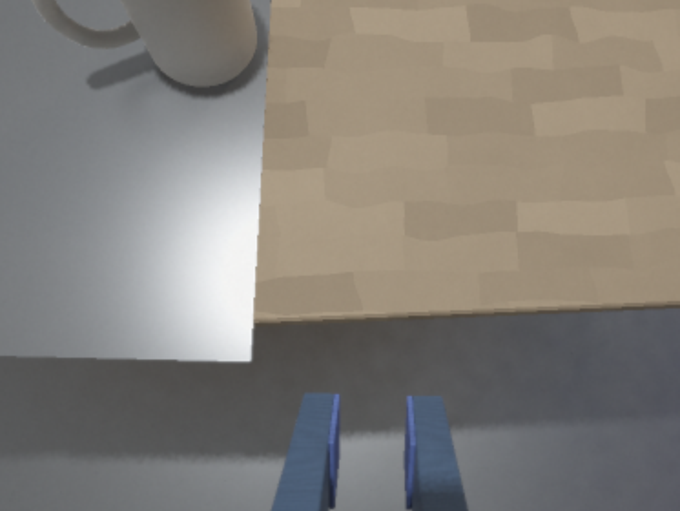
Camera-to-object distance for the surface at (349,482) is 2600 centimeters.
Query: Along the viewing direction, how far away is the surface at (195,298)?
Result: ~33.9 centimeters
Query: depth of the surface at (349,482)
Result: About 101.7 centimeters, going by the photo. Is 2600 centimeters a typo?
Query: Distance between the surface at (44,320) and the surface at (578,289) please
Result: ~30.6 centimeters
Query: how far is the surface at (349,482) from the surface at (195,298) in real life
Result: ~78 centimeters
